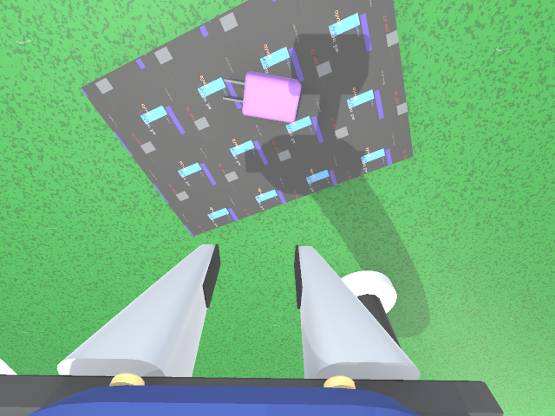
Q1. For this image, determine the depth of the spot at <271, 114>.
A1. 200 mm

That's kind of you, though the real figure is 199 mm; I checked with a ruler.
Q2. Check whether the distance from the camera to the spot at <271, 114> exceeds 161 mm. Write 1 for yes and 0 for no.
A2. 1

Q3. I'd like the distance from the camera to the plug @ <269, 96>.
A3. 192 mm

